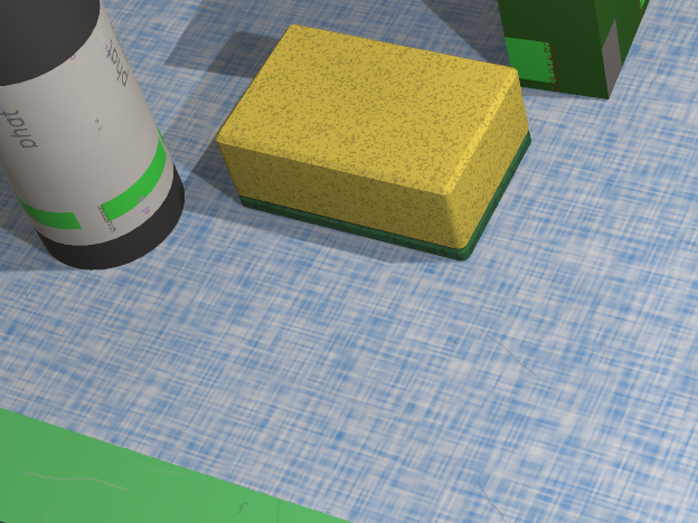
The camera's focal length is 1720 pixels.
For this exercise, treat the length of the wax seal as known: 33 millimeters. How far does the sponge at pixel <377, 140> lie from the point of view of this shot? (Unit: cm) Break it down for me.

Real span: about 10.4 cm
Opposite edges: (239, 102), (514, 171)
Apparent span = sqrt((514 - 239)^2 + (171 - 102)^2) = 284 px
Distance = focal length * real span / apparent span = 1720 * 10.4 / 284 = 63.0 cm
